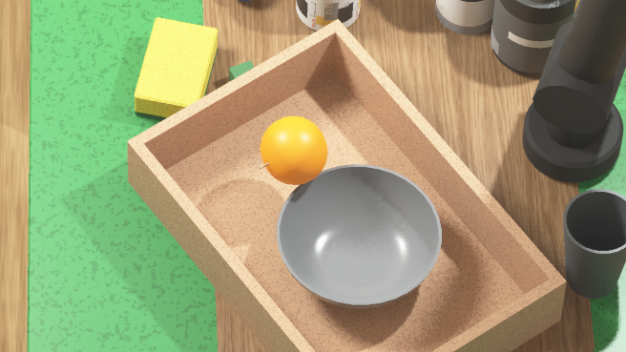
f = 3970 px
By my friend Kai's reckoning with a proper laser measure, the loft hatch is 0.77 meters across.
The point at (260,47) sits 4.1 meters from the camera.
